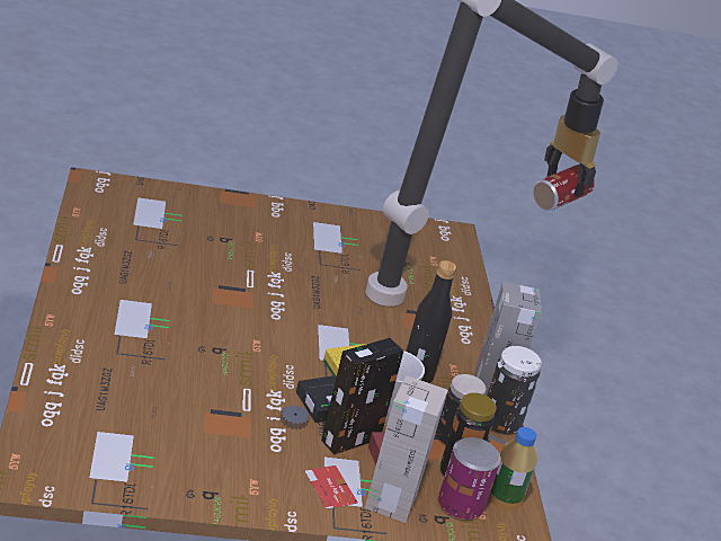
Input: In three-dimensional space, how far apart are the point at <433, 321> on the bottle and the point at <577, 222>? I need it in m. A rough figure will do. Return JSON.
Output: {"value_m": 2.6}
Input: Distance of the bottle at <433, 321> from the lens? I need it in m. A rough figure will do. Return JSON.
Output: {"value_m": 2.2}
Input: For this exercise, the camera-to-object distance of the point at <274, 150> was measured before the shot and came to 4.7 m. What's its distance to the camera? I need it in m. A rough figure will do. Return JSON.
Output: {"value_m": 4.7}
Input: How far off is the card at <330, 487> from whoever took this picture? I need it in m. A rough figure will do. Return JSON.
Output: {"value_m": 2}
